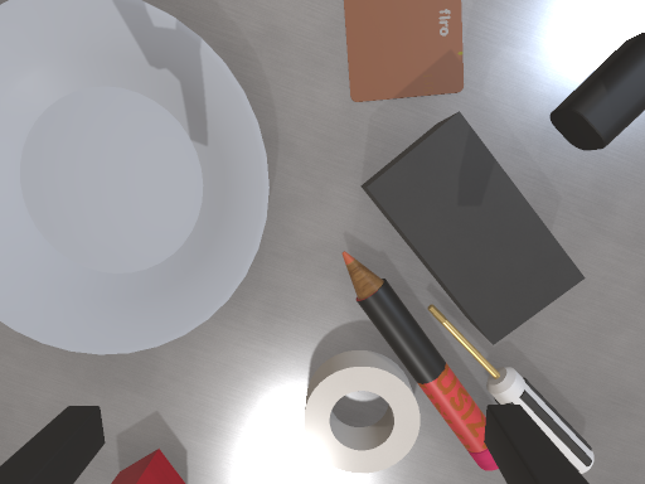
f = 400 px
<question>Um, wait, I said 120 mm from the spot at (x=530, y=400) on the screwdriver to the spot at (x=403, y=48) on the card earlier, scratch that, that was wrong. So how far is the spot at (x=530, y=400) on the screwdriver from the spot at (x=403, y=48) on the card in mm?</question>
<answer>180</answer>
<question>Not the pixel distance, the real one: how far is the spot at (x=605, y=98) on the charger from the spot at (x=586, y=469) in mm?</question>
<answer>177</answer>
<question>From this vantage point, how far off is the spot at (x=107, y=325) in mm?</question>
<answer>197</answer>
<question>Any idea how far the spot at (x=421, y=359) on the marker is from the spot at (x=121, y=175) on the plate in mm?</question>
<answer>172</answer>
